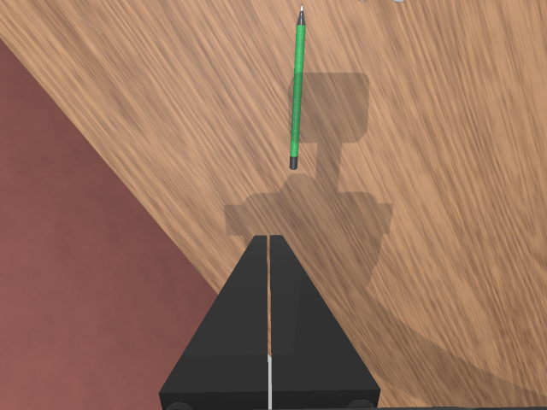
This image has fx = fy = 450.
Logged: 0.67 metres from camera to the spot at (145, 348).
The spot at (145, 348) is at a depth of 0.67 metres.
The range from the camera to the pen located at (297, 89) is 0.287 metres.
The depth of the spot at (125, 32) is 0.273 metres.
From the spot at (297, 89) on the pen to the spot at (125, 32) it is 0.11 metres.
